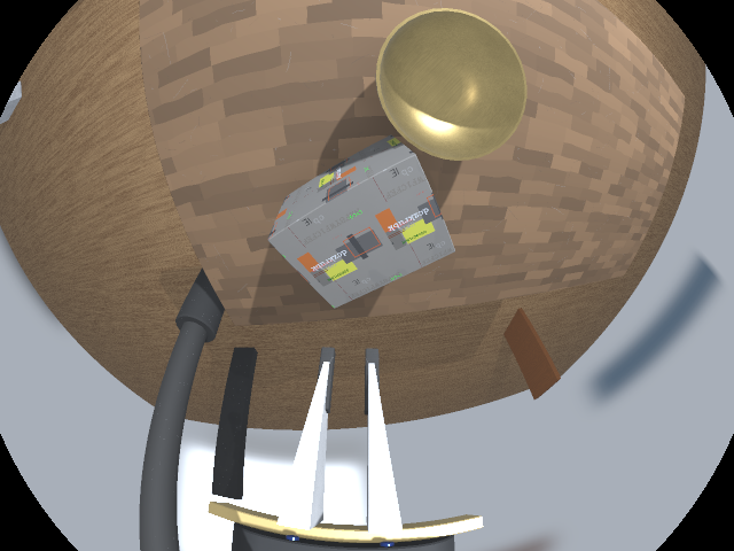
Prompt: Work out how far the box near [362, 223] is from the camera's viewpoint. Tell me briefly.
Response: Close to 20.6 centimeters.

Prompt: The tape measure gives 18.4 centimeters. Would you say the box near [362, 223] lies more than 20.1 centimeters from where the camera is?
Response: No.

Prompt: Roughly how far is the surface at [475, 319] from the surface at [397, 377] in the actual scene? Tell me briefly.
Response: It comes to 98.2 centimeters.

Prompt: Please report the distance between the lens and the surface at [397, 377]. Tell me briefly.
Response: The depth is 229 centimeters.

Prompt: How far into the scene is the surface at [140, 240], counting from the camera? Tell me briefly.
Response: That's 102.3 centimeters.

